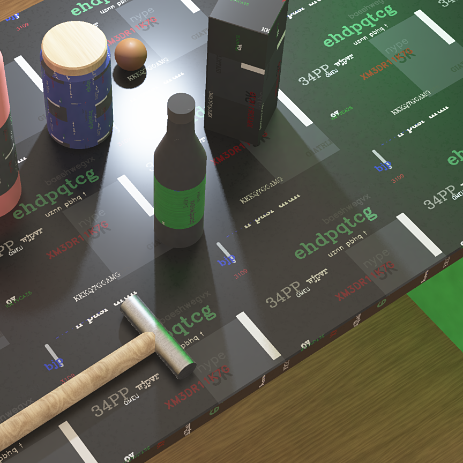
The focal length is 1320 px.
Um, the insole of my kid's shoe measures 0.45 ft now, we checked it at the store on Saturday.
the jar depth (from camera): 5 ft
